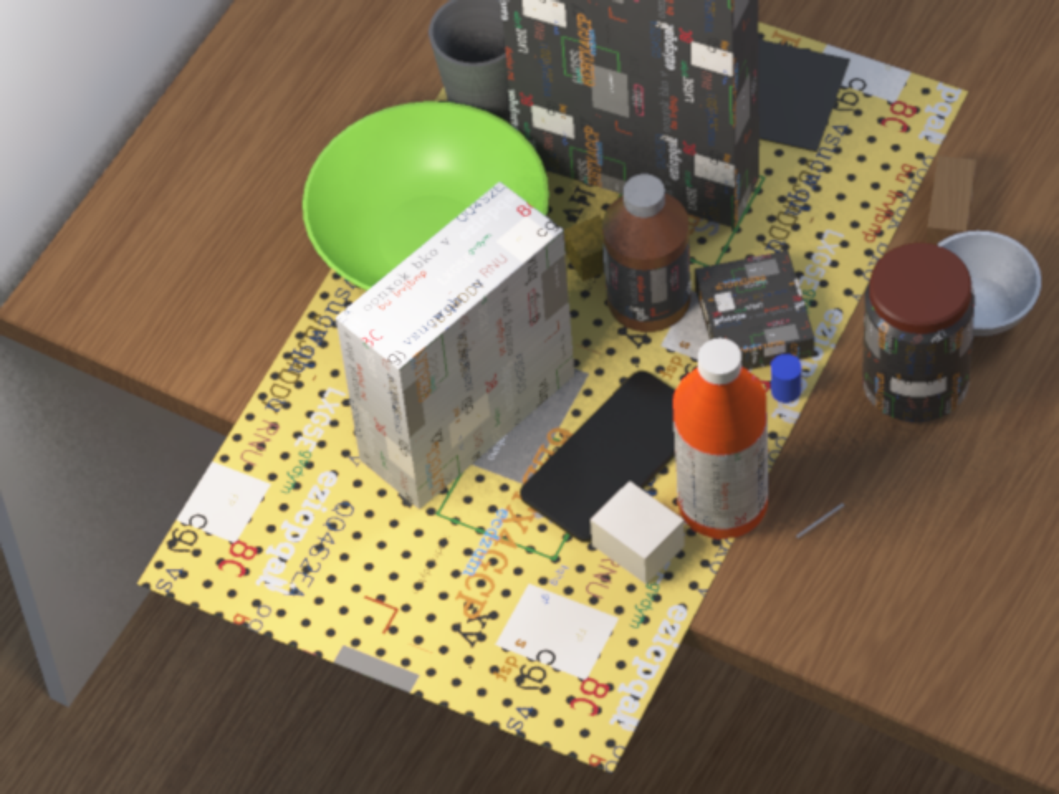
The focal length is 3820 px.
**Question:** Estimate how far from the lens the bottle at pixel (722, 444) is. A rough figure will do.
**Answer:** Maybe 2.7 m.

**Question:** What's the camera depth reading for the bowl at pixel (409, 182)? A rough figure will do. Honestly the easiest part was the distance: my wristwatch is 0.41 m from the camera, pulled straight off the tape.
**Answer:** It's about 3 m away.

